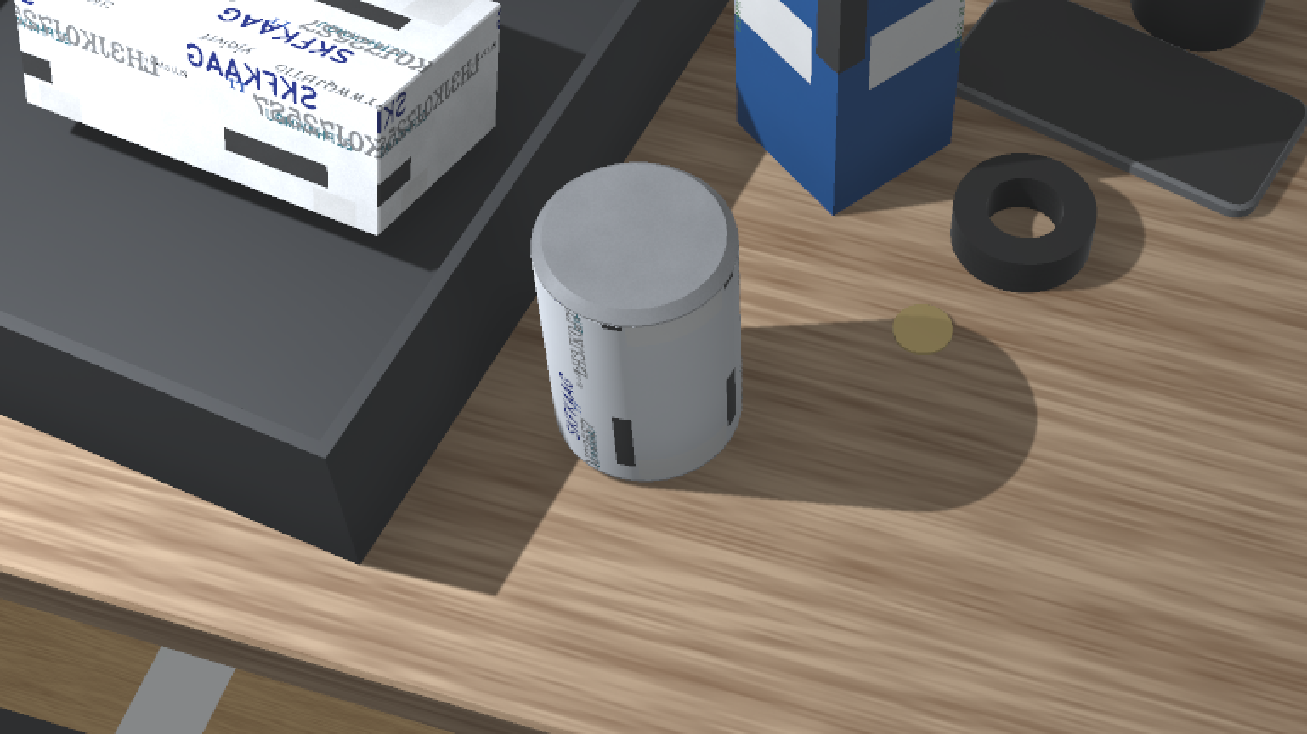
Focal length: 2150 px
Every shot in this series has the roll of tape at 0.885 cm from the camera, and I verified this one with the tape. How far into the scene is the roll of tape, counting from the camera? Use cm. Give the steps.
0.885 cm can't be right, so I'll go by the picture.
Actual span ≈ 5.9 cm
Edge pixels: (952, 214), (1093, 231)
Span in pixels = sqrt((1093 - 952)^2 + (231 - 214)^2) = 142 px
Depth = focal length * actual span / span in pixels = 2150 * 5.9 / 142 = 89.3 cm
